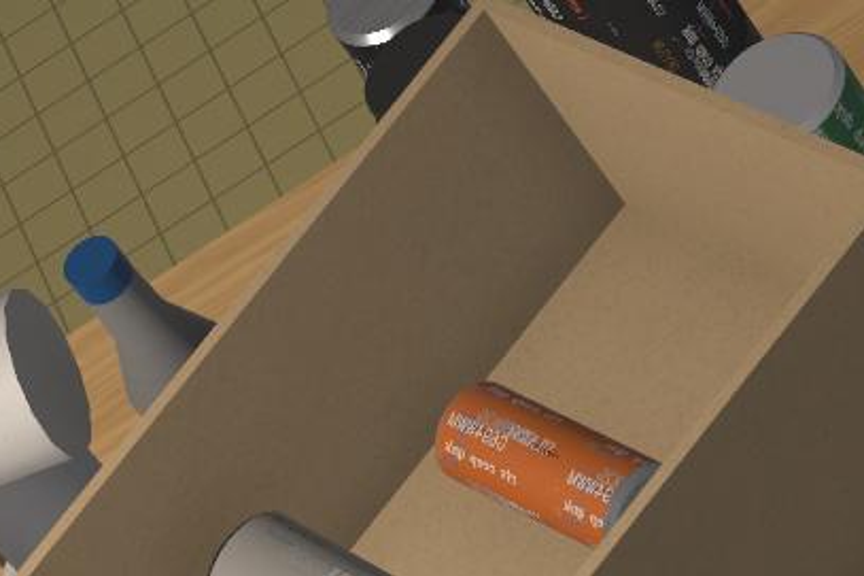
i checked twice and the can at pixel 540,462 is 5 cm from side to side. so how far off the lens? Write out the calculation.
Real span ~ 5.0 cm (your figure)
Opposite edges: (517, 508), (564, 415)
Span in the image = sqrt((564 - 517)**2 + (508 - 415)**2) = 104 px
Focal length ~ 7070 px
Distance from the camera = focal length * real span / span in the image = 7070 * 5.0 / 104 = 339.9 cm
